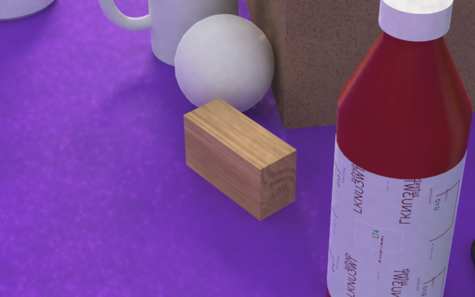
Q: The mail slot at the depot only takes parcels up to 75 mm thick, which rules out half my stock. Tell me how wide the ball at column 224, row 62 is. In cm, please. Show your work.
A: Depth ≈ 63.2 cm
Opposite edges: (175, 56), (274, 67)
Apparent size = √((274 - 175)² + (67 - 56)²) = 100 px
Focal length ≈ 970 px
Actual size = depth · apparent size / focal length = 63.2 · 100 / 970 = 6.5 cm
